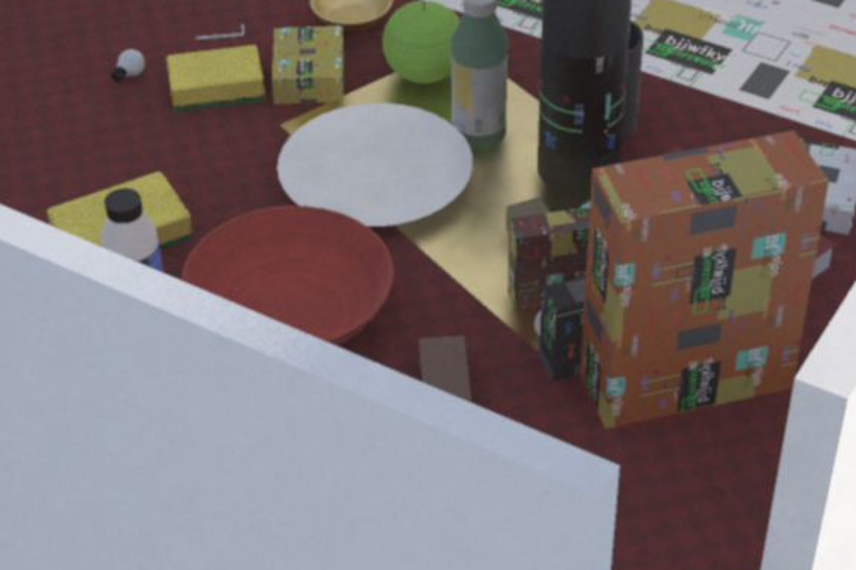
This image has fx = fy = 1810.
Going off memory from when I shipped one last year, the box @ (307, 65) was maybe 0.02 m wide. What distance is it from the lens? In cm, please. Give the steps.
Real span: about 6.7 cm
Edge pixels: (273, 65), (341, 65)
Span in pixels = 341 - 273 = 68 px
Distance = focal length * real span / span in pixels = 1810 * 6.7 / 68 = 178.3 cm
